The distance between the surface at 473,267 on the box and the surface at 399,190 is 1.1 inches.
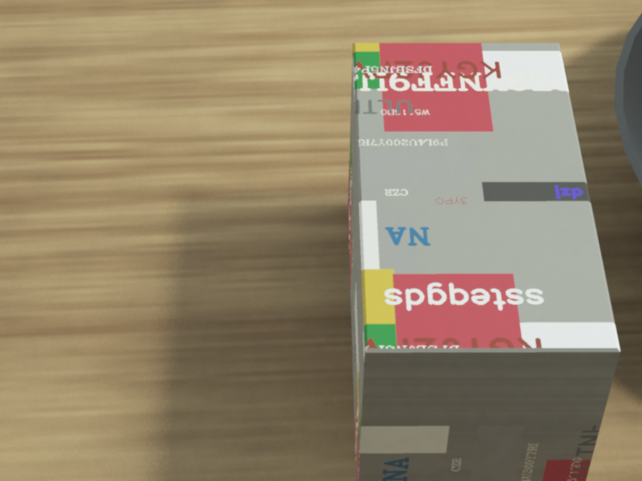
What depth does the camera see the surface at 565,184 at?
That's 12.5 inches.
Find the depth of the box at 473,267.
11.8 inches.
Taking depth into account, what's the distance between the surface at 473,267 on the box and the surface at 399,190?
I get 1.1 inches.
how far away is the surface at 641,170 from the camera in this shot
14 inches.
